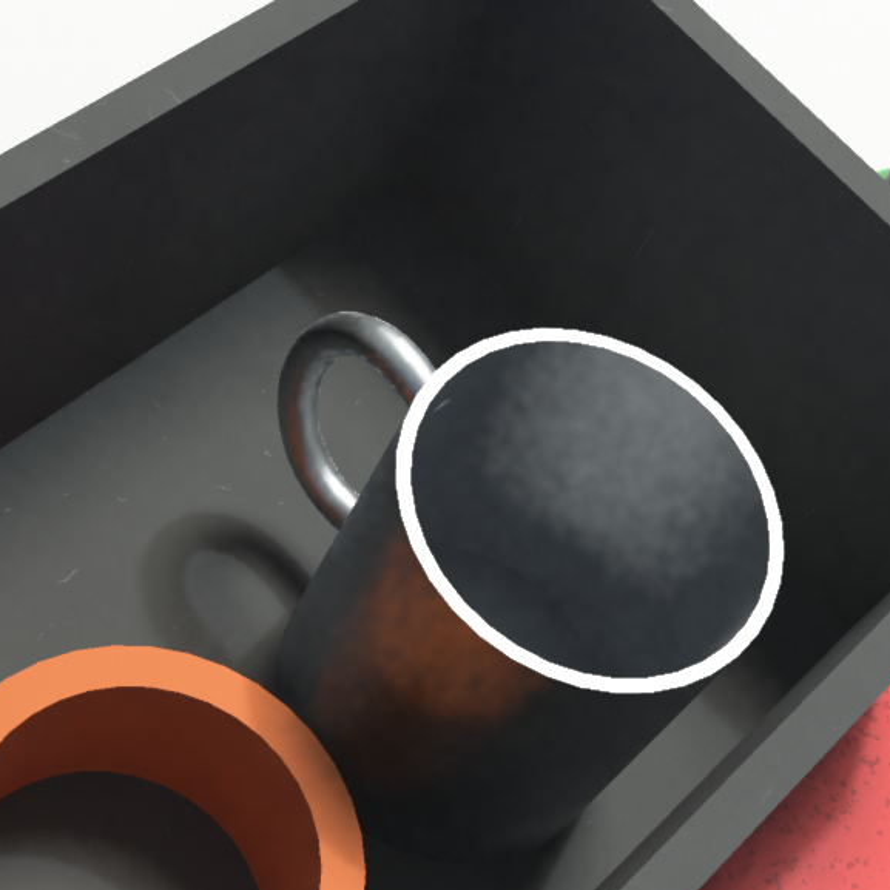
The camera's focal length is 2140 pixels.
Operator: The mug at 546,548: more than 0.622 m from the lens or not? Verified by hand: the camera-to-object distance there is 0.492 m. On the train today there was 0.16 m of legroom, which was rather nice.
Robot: no
